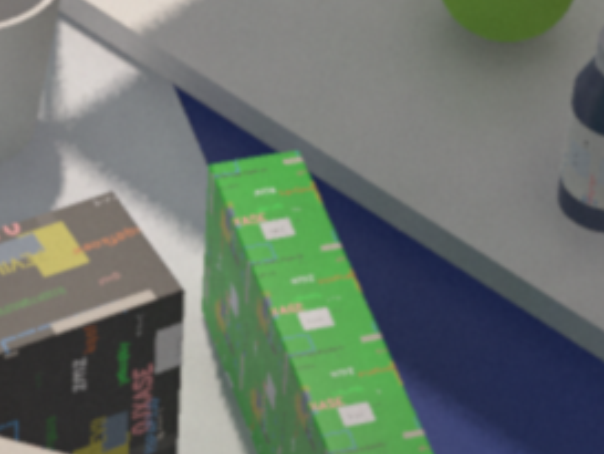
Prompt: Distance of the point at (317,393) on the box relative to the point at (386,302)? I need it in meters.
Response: 0.17 m.

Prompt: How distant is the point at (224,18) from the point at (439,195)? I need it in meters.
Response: 0.16 m.

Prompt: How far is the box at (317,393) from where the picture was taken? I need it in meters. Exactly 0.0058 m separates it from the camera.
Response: That 0.0058 m doesn't fit this picture. I'd estimate 1.29 m.

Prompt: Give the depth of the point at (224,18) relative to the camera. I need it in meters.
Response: 1.57 m.

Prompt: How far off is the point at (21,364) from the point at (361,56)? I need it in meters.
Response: 0.39 m.

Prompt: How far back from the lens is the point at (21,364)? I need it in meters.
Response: 1.2 m.

